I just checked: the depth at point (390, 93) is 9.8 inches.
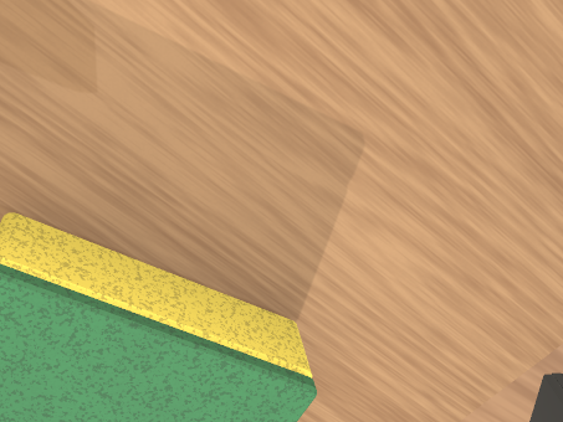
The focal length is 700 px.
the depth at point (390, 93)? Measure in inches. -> 9.8 inches
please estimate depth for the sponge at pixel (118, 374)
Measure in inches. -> Roughly 9.3 inches
